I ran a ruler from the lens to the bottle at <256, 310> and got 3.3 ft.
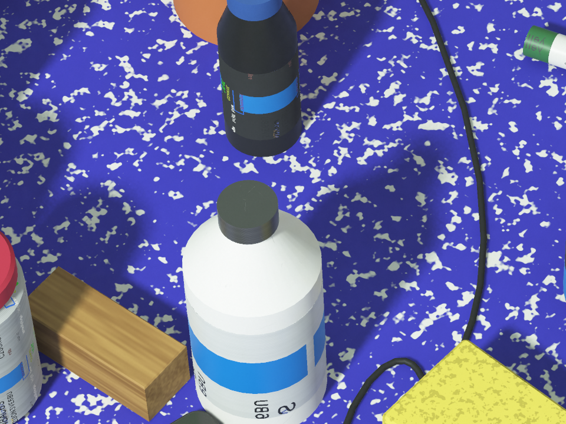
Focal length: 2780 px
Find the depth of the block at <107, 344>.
Approx. 3.5 ft.
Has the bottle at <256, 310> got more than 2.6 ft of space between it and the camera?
Yep.
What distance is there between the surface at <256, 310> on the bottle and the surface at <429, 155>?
Approx. 0.6 ft.
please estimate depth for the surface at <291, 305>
Approx. 3.3 ft.
